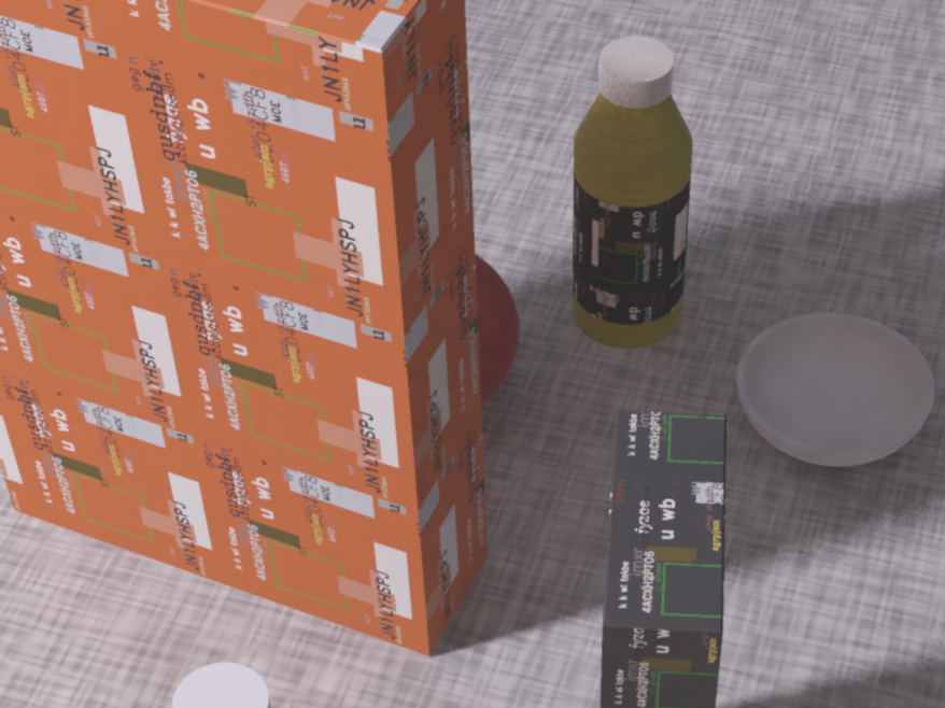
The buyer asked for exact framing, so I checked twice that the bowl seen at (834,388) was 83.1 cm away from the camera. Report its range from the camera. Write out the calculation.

Depth = 83.1 cm (your figure)
No estimate is needed, so the answer is 83.1 cm.
